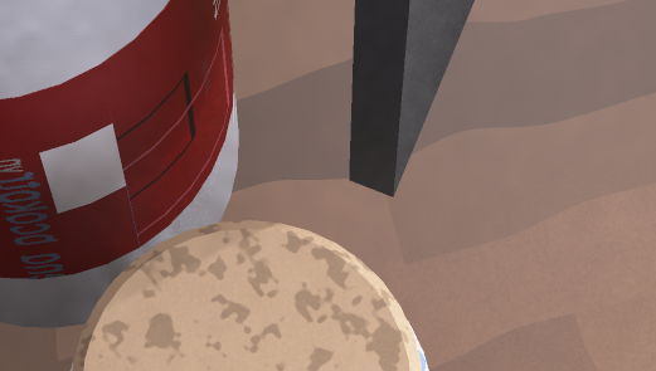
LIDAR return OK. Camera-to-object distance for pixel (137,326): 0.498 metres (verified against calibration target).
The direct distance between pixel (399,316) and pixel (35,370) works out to 0.139 metres.
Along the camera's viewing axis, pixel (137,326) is 0.498 metres out.
